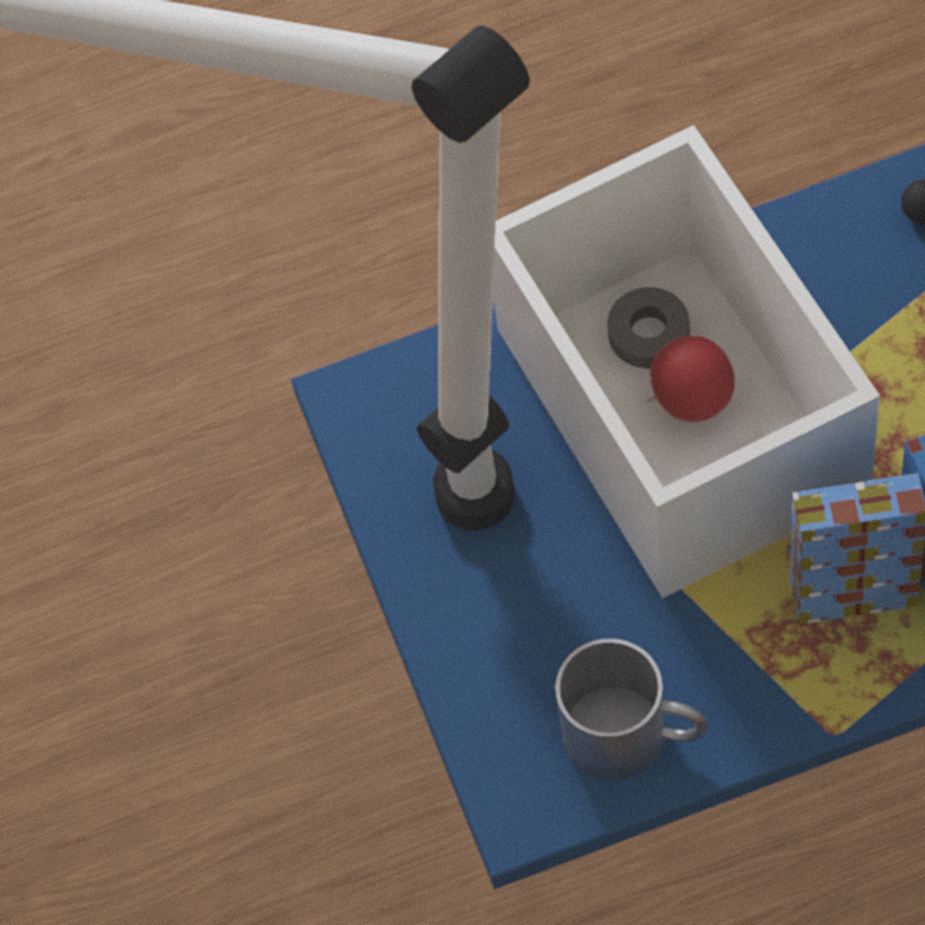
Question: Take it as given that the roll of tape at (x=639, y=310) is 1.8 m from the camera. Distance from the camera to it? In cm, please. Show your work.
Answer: Depth = 180.0 cm (your figure)
Answer: 180.0 cm
